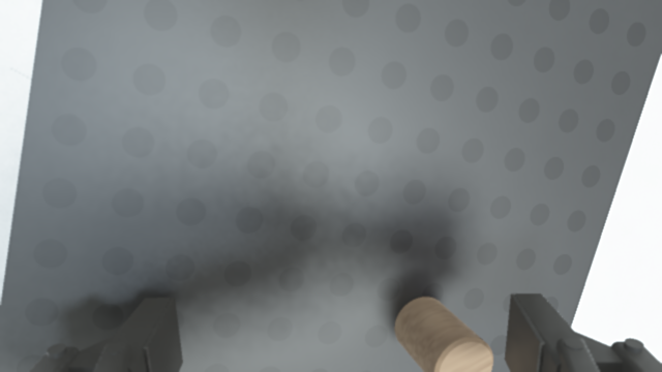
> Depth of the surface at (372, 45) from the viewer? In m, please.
0.174 m
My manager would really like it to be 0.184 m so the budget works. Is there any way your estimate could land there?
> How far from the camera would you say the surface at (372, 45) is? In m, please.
0.174 m
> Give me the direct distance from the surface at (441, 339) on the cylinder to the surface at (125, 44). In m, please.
0.132 m
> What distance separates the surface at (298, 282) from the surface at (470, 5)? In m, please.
0.111 m
